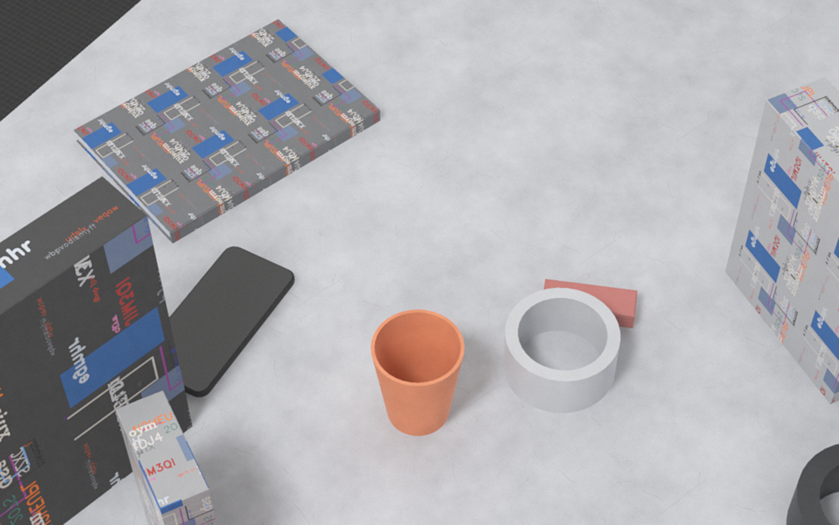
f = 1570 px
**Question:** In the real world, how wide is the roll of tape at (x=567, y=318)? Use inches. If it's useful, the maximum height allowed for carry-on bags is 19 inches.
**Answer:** Looks like 4 inches.

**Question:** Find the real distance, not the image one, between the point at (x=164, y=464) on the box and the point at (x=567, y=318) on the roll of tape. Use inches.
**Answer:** My estimate is 16 inches.

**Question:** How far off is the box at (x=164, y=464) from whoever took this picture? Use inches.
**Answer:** Somewhere near 44 inches.

